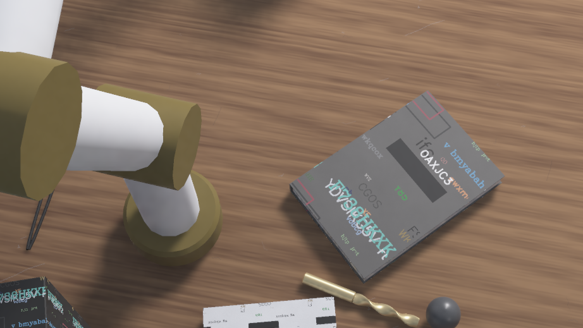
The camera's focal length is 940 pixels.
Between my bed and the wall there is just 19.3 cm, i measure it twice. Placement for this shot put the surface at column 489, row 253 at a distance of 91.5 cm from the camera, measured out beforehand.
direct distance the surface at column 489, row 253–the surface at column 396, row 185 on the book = 11.3 cm
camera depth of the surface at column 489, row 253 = 91.5 cm
